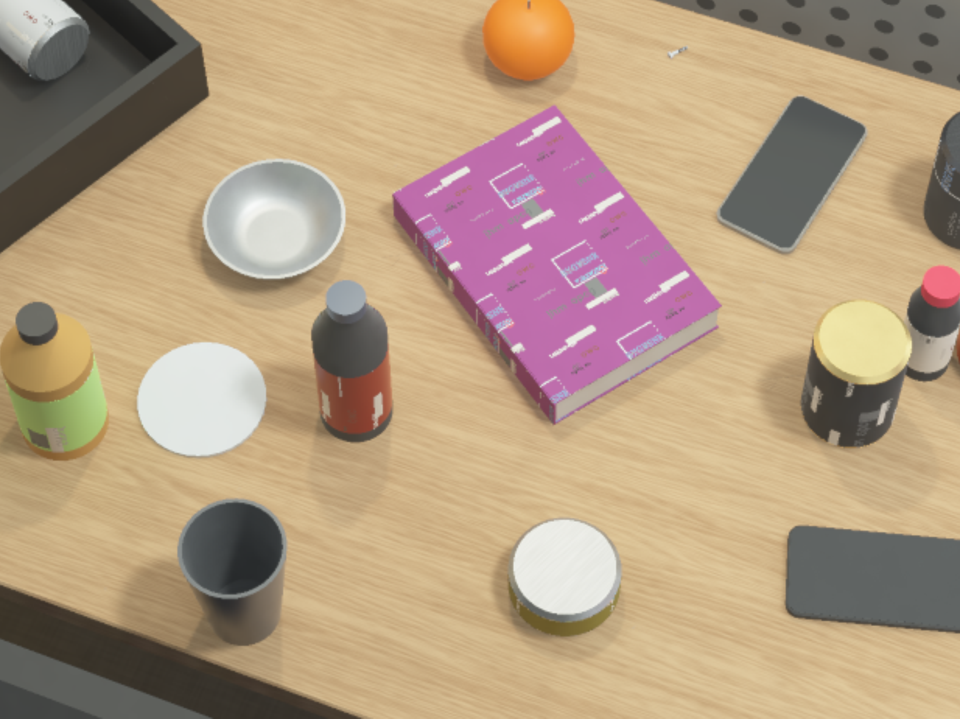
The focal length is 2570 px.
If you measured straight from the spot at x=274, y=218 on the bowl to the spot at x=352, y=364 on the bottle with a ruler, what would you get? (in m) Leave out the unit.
0.25

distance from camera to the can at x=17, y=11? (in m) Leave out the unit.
2.19

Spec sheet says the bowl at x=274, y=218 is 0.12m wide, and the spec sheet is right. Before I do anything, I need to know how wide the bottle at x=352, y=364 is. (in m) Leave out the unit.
0.06

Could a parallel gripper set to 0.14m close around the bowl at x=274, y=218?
Yes

